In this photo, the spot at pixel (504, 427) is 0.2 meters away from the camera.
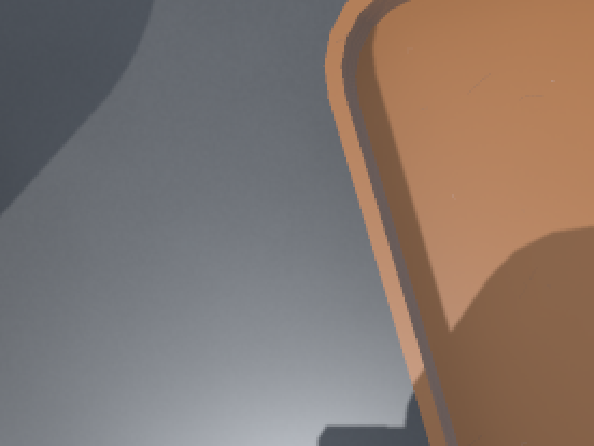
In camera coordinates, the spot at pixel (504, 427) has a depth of 0.2 meters.
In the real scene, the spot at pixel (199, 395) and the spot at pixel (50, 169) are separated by 0.06 meters, point to point.
